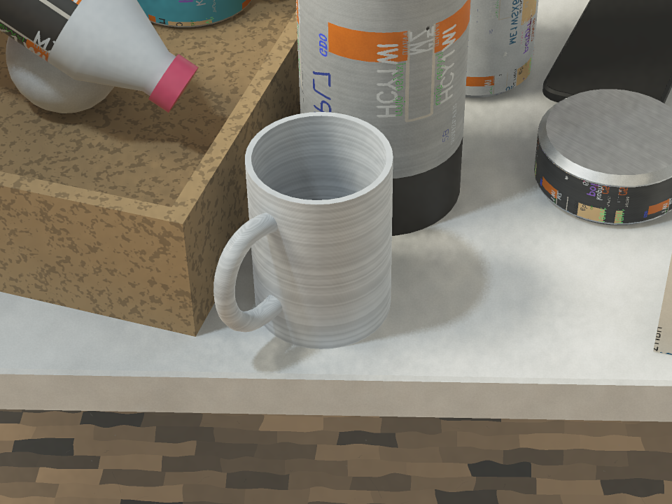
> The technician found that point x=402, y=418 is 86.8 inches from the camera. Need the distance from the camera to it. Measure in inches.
86.8 inches.
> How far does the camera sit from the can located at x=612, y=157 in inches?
Approximately 36.7 inches.
